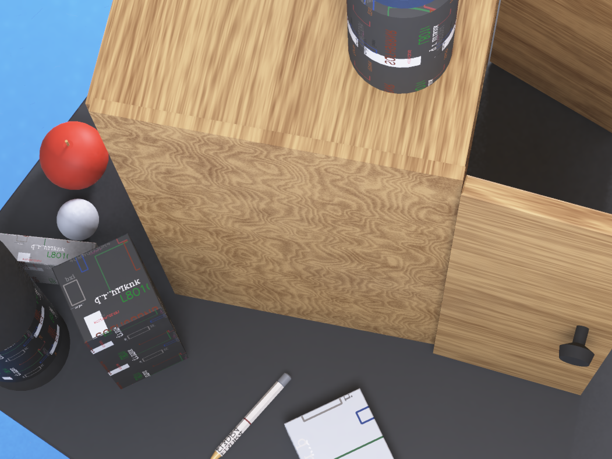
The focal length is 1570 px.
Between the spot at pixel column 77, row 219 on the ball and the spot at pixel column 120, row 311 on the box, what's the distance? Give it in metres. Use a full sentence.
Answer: Going straight from the spot at pixel column 77, row 219 on the ball to the spot at pixel column 120, row 311 on the box covers 0.214 m.
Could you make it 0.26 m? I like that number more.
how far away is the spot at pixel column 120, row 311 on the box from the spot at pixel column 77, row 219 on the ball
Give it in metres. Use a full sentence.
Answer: Going straight from the spot at pixel column 77, row 219 on the ball to the spot at pixel column 120, row 311 on the box covers 0.214 m.
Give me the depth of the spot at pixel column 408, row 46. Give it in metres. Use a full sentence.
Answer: Along the camera's viewing axis, the spot at pixel column 408, row 46 is 0.947 m out.
